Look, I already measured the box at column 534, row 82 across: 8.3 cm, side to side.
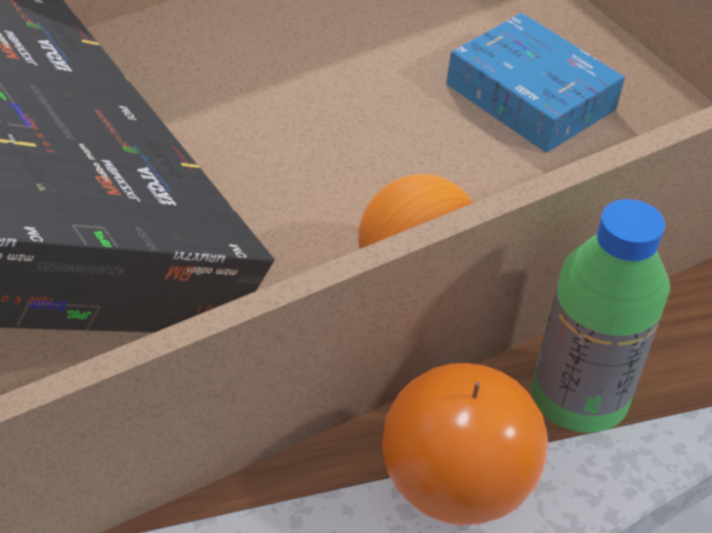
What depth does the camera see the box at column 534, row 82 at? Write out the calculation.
Actual span ≈ 8.3 cm (from the question)
Endpoints: (468, 41), (596, 121)
Span in the image = sqrt((596 - 468)^2 + (121 - 41)^2) = 151 px
Focal length ≈ 1450 px
Distance from the camera = focal length * actual span / span in the image = 1450 * 8.3 / 151 = 79.7 cm
